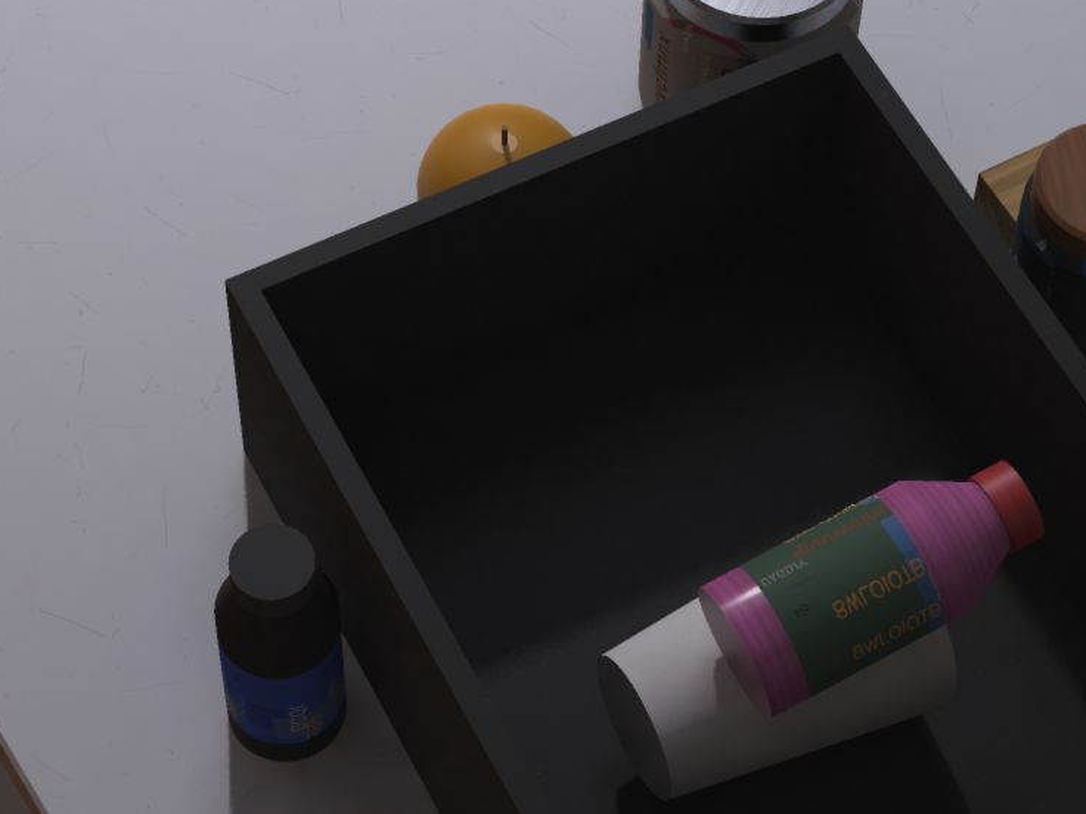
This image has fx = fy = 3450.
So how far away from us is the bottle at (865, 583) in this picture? About 116.8 centimeters.
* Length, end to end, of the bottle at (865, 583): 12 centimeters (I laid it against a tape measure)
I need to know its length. 12 centimeters.
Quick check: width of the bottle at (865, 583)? About 5 centimeters.
